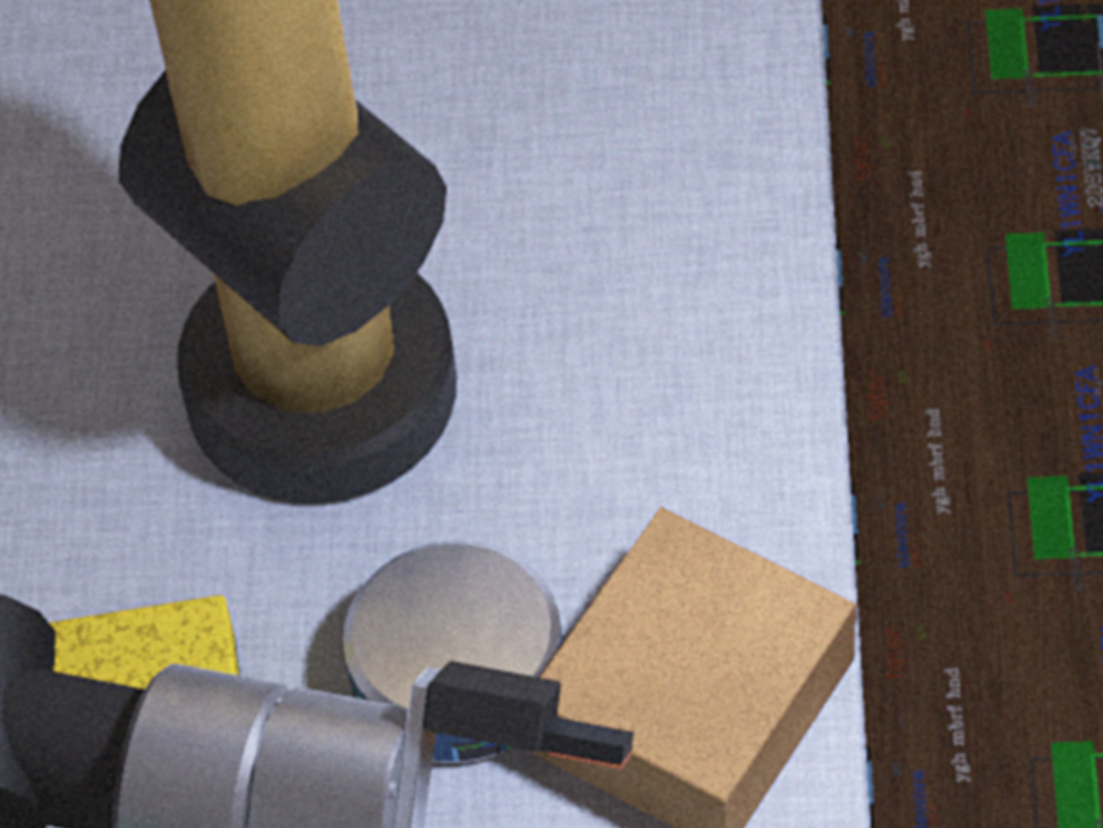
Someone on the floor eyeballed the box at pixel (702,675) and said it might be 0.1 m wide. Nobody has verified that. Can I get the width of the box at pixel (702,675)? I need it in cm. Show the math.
Distance from the camera ≈ 144.5 cm
Endpoints: (582, 619), (803, 736)
Size in pixels = √((803 − 582)² + (736 − 619)²) = 250 px
Focal length ≈ 3760 px
Real size = distance from the camera × size in pixels ÷ focal length = 144.5 × 250 ÷ 3760 = 9.6 cm
